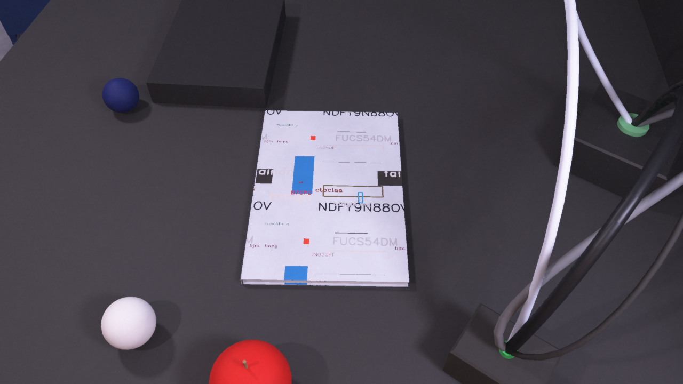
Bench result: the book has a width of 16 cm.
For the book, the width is 16 cm.
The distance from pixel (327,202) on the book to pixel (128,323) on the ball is 22.7 cm.
